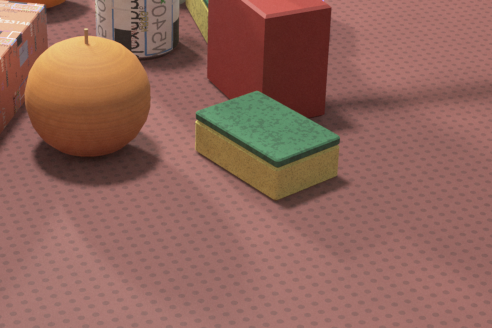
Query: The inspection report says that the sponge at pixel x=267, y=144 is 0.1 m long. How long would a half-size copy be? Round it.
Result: It works out to 0.05 m.
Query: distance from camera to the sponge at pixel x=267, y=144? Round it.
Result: It's 0.84 m away.
